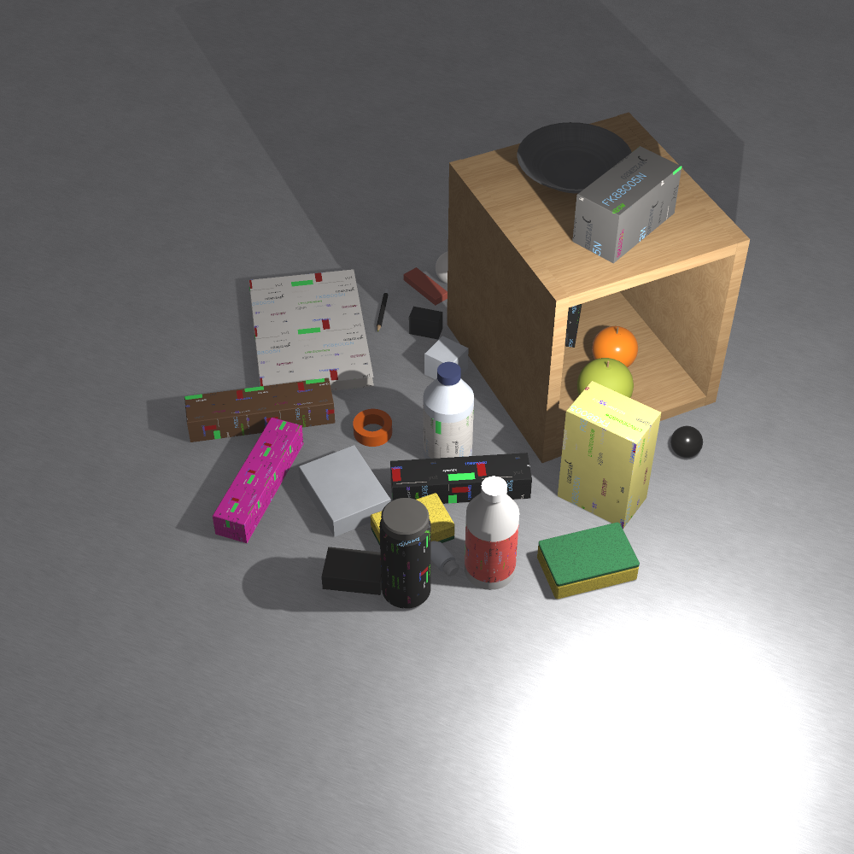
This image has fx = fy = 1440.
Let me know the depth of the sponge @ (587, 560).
177 cm

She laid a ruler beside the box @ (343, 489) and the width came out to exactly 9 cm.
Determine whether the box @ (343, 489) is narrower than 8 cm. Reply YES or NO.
NO

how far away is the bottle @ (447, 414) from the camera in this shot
191 cm

